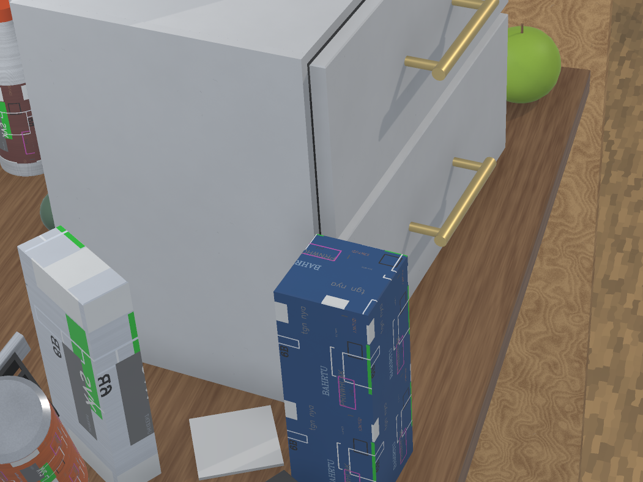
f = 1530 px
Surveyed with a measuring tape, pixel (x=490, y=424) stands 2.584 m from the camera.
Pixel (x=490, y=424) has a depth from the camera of 2.584 m.
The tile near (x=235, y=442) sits 1.519 m from the camera.
